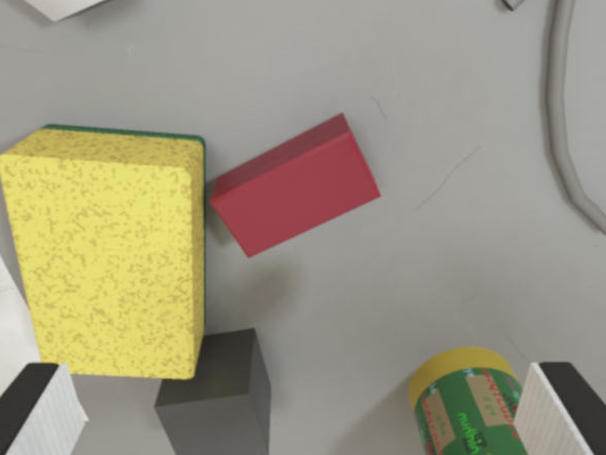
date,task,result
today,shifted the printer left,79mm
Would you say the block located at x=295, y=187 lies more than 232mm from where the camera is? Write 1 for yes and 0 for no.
0
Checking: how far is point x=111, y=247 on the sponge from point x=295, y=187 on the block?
Approx. 73mm.
